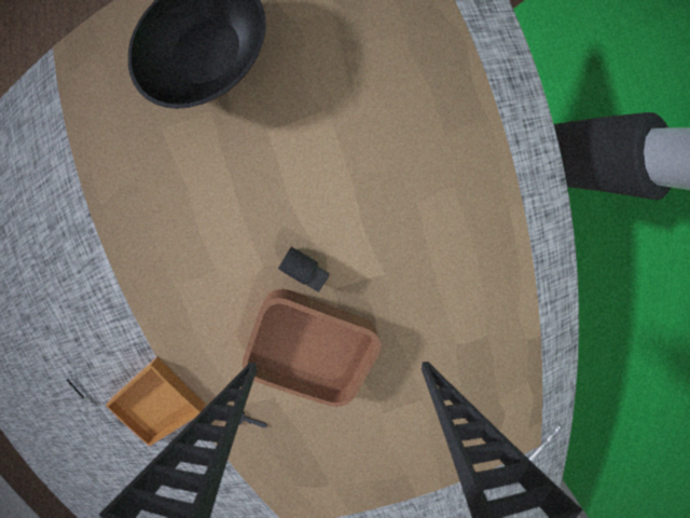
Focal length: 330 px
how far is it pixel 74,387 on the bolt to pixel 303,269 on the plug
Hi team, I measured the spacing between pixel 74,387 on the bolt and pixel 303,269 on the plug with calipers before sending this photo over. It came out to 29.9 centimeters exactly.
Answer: 29.9 centimeters
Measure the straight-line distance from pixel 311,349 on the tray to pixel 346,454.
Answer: 13.4 centimeters
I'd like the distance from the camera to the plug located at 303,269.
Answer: 22.3 centimeters
